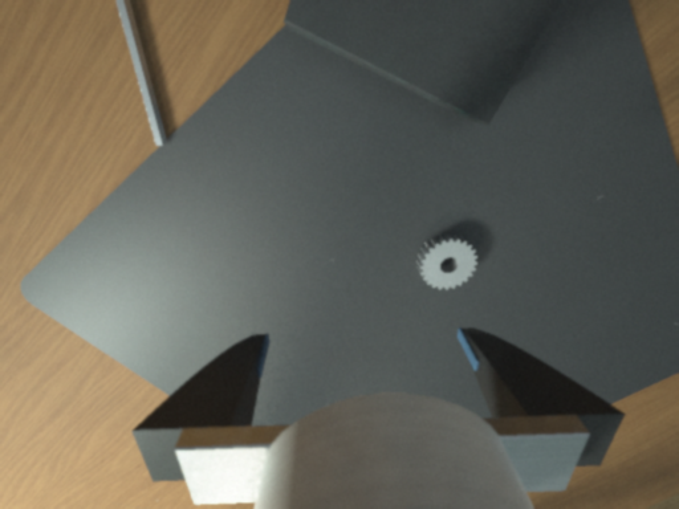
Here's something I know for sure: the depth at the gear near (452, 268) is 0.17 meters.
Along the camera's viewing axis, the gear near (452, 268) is 0.17 meters out.
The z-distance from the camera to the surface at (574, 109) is 0.14 meters.
